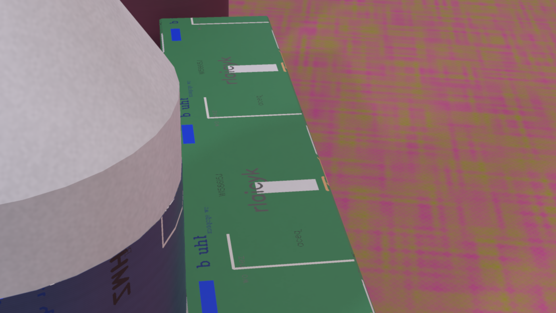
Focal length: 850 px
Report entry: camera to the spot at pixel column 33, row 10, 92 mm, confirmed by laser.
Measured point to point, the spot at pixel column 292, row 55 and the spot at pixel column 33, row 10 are 236 mm apart.
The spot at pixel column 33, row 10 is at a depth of 92 mm.
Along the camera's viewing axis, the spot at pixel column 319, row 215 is 183 mm out.
